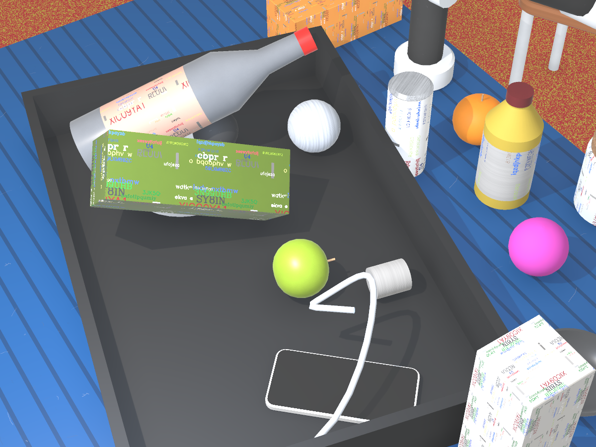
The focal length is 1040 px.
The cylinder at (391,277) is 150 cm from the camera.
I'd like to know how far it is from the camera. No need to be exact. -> 150 cm
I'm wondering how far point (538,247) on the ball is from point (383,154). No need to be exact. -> About 29 cm
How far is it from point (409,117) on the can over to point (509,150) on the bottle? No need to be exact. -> About 16 cm
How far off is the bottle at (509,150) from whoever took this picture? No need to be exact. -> About 156 cm
